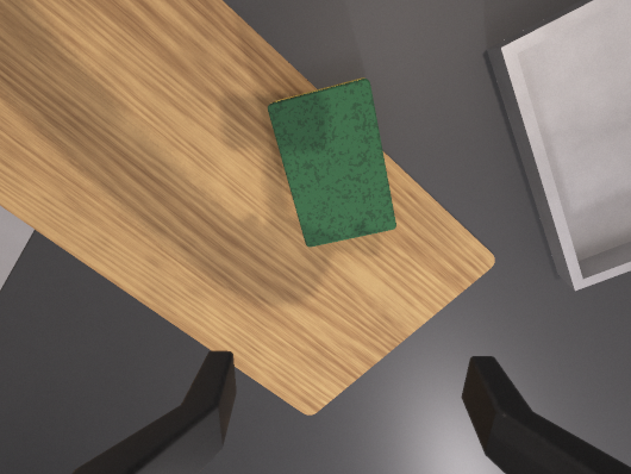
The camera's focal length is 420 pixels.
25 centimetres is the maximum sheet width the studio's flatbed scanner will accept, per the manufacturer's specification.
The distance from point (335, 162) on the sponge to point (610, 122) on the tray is 19 centimetres.
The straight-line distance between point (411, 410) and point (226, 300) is 21 centimetres.
